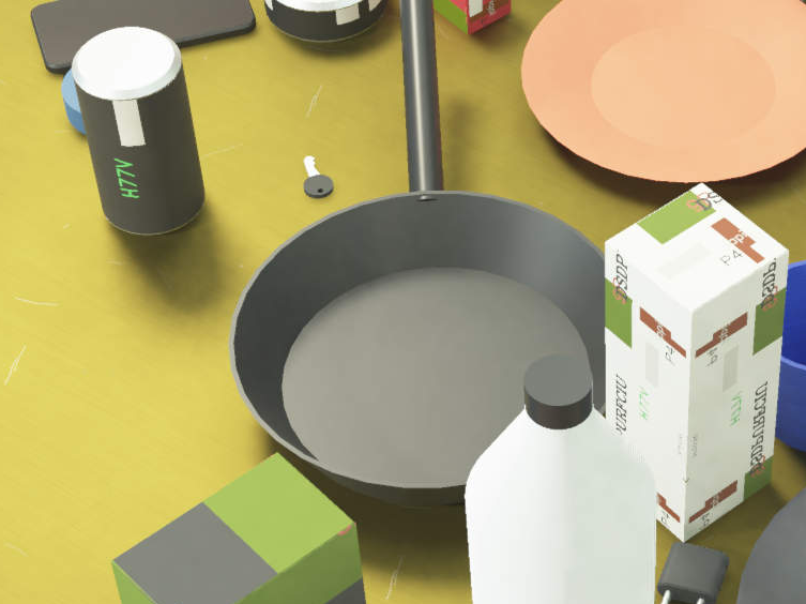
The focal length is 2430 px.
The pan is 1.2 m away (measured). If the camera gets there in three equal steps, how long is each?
0.4 m
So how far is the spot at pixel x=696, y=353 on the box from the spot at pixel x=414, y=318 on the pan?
0.2 m
